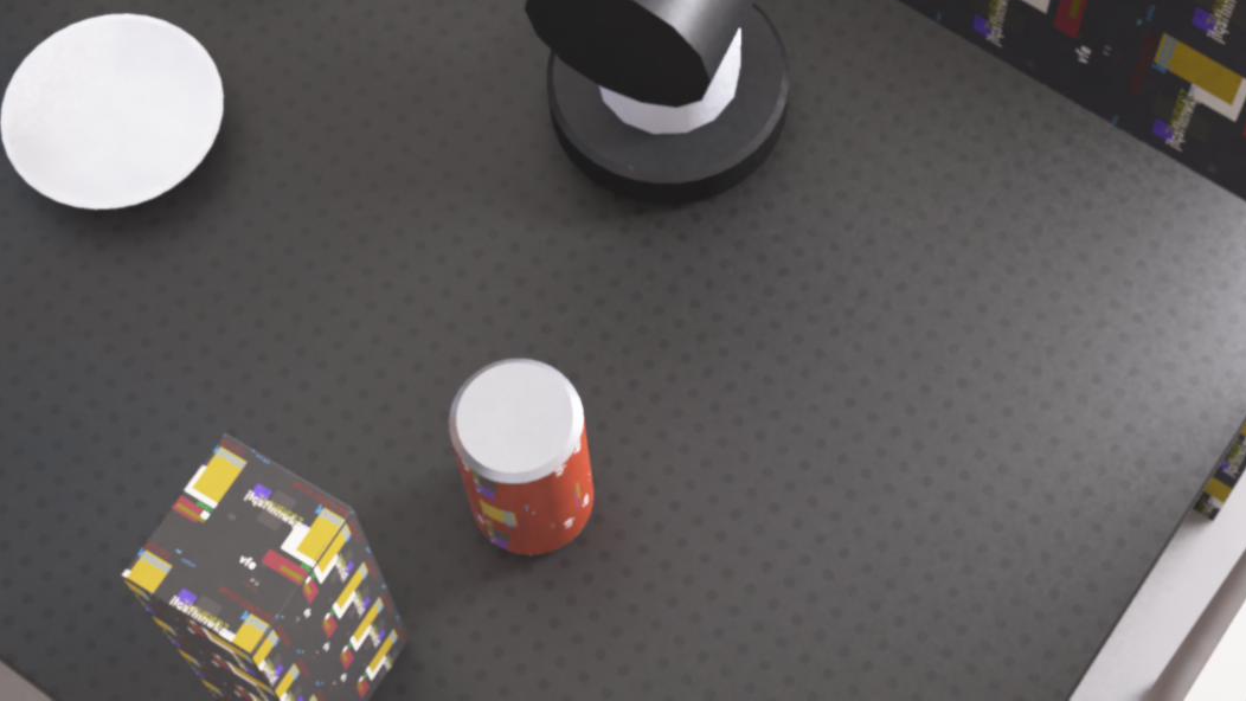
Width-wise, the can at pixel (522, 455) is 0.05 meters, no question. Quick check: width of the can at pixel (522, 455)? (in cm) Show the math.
True size ≈ 5.0 cm (your figure)
Answer: 5.0 cm
